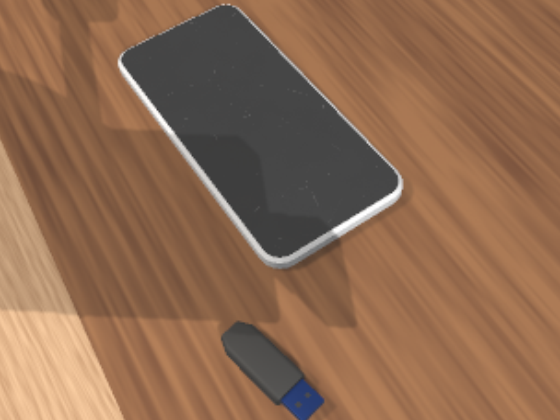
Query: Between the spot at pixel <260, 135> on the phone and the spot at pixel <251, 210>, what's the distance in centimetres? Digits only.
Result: 4.4
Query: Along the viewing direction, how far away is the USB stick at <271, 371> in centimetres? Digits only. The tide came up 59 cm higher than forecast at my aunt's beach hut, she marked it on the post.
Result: 26.7
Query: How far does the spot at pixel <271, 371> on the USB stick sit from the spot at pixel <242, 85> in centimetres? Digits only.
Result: 15.3
